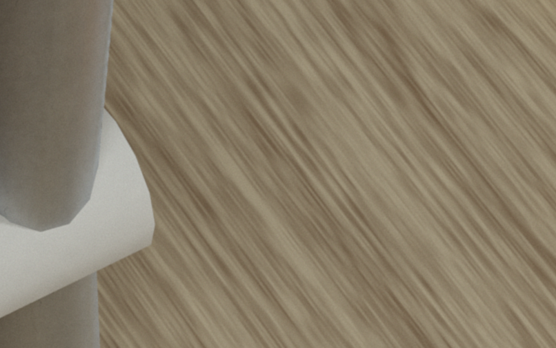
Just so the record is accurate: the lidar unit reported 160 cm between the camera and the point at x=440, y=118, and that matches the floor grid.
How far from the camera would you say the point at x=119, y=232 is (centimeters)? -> 130.7 cm
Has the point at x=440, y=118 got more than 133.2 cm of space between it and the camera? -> yep
